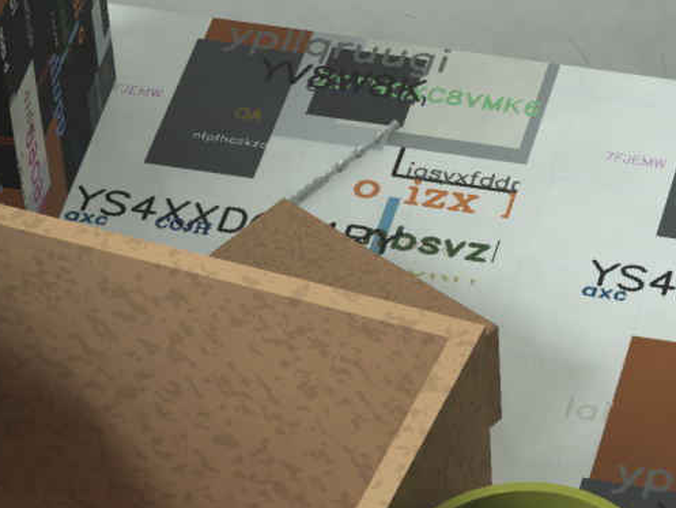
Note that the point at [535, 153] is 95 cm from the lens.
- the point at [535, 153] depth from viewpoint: 95 cm.
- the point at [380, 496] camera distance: 74.9 cm.
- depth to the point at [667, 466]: 87.6 cm.
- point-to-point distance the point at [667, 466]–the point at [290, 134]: 13.8 cm.
